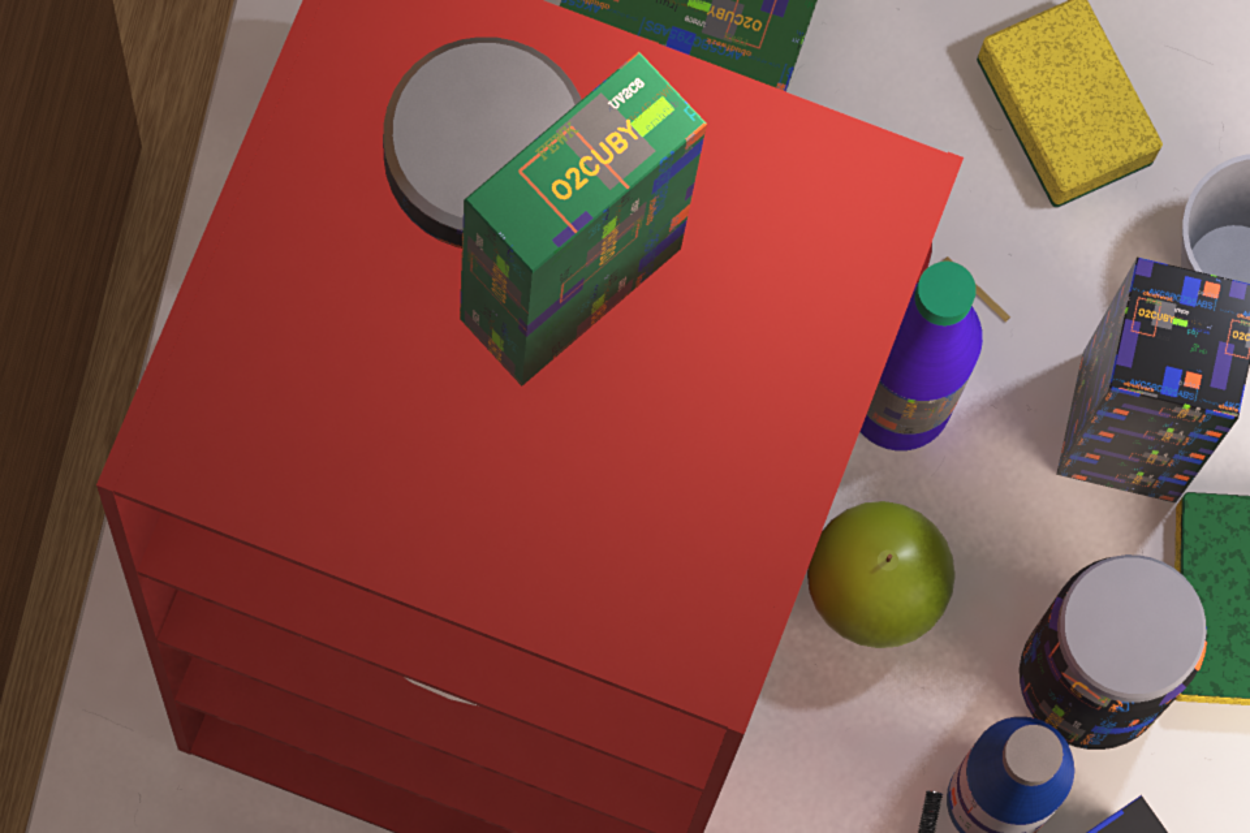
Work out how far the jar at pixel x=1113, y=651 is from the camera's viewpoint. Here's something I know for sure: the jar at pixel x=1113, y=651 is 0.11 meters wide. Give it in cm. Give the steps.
Actual size ≈ 11.0 cm (your figure)
Endpoints: (1052, 603), (1176, 698)
Apparent size = √((1176 - 1052)² + (698 - 603)²) = 156 px
Focal length ≈ 4430 px
Depth = focal length · actual size / apparent size = 4430 · 11.0 / 156 = 312.4 cm
